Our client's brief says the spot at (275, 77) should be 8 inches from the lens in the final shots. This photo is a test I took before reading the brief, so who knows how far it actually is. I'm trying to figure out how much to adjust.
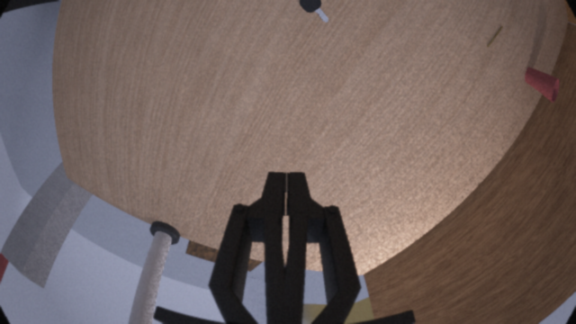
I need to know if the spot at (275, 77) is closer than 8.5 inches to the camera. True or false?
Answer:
false
